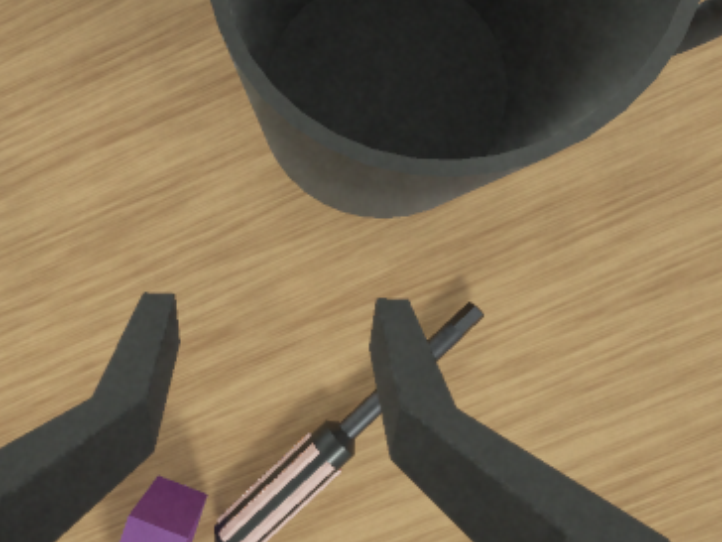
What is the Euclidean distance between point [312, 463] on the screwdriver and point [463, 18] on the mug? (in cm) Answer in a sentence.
Measured point to point, point [312, 463] on the screwdriver and point [463, 18] on the mug are 16 centimetres apart.
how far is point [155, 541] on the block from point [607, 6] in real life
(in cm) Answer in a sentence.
From point [155, 541] on the block to point [607, 6] it is 18 centimetres.
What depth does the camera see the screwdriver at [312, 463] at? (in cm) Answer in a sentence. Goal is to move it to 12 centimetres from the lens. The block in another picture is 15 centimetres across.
Measured from the camera, the screwdriver at [312, 463] is 18 centimetres away.
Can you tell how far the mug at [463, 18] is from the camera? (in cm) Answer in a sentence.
The depth of the mug at [463, 18] is 19 centimetres.
